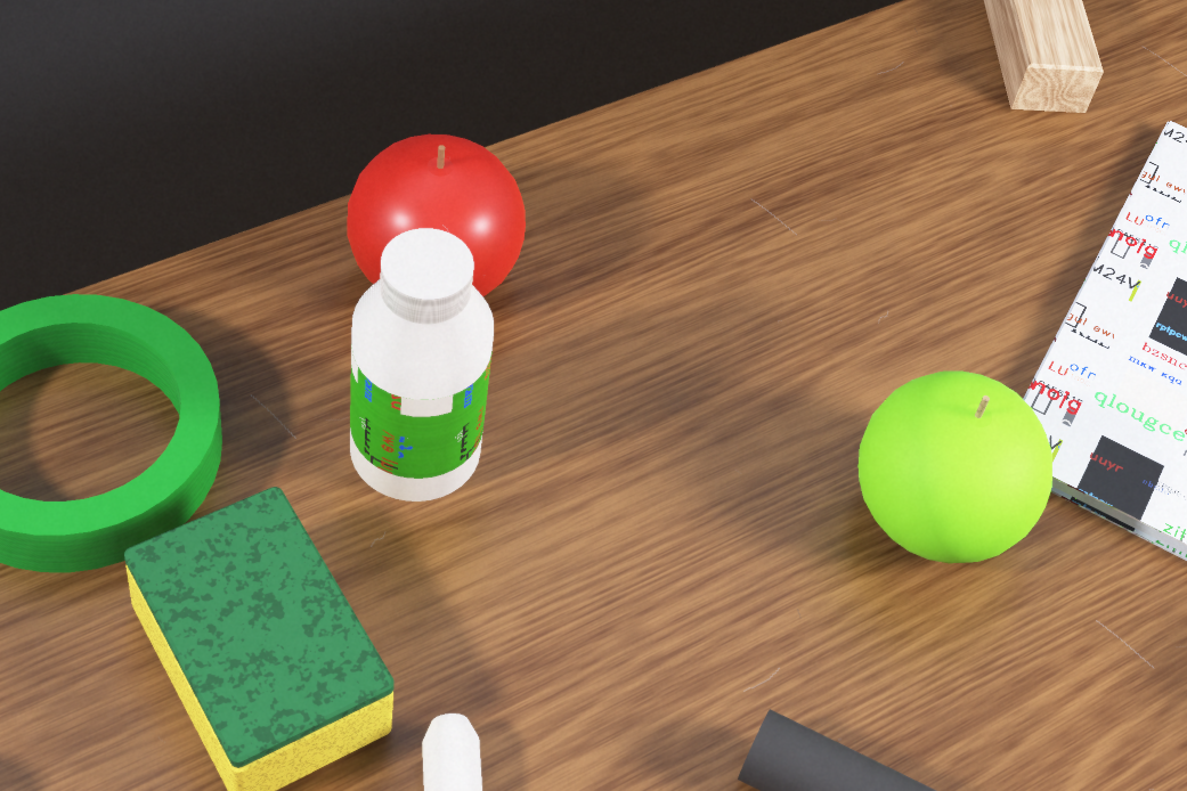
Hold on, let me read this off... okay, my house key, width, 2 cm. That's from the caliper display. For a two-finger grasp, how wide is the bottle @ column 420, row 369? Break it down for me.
Distance from the camera ≈ 63.3 cm
Opposite edges: (351, 361), (489, 368)
Span in pixels = √((489 - 351)² + (368 - 361)²) = 138 px
Focal length ≈ 1880 px
Physical span = distance from the camera · span in pixels / focal length = 63.3 · 138 / 1880 = 4.6 cm
